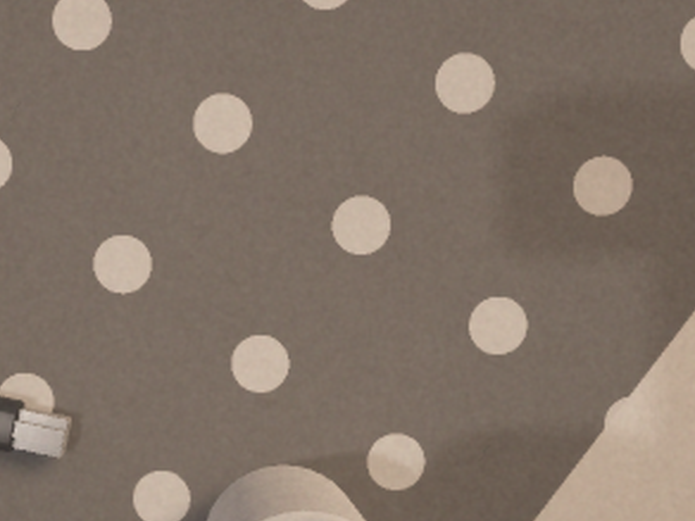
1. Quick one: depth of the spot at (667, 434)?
266 millimetres
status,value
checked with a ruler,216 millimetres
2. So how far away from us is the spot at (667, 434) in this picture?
216 millimetres
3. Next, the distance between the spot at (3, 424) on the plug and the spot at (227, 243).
70 millimetres
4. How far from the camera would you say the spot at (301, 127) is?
204 millimetres
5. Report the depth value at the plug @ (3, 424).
178 millimetres
